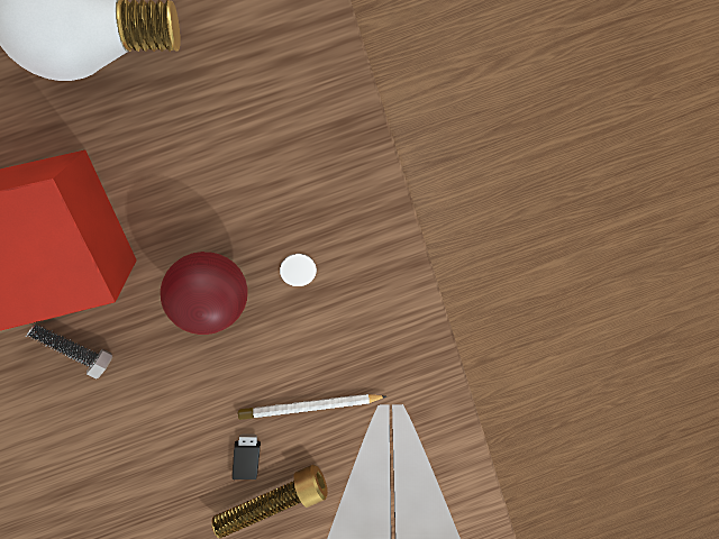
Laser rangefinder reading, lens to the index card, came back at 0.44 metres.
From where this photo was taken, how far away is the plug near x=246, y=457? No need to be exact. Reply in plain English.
Somewhere near 0.48 metres.
